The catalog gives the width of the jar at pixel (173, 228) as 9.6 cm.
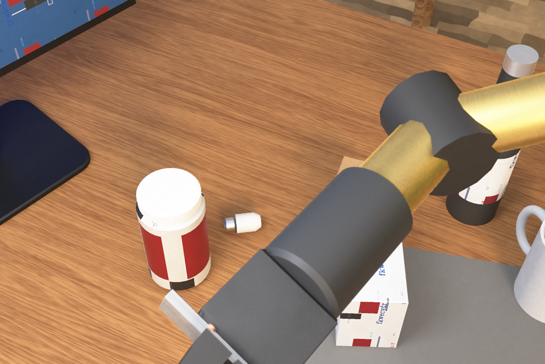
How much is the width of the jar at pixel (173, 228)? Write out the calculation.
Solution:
Actual span = 9.6 cm (given)
Answer: 9.6 cm
